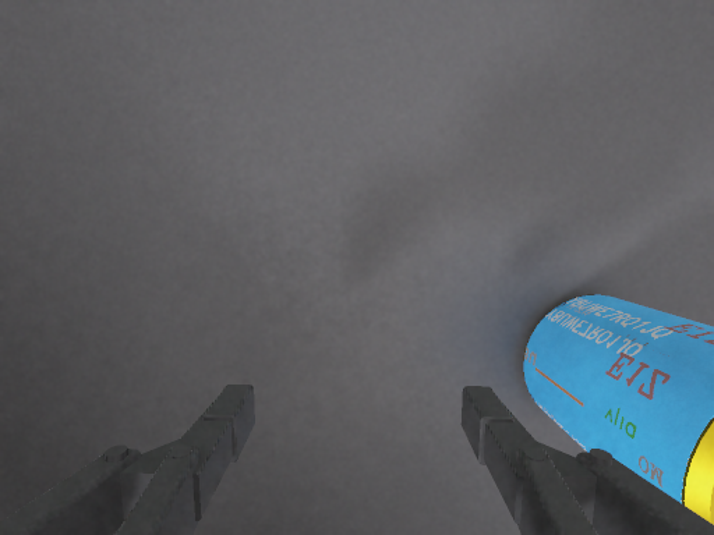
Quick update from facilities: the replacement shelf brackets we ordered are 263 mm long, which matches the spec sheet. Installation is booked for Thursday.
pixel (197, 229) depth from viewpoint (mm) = 204
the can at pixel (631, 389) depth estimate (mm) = 145
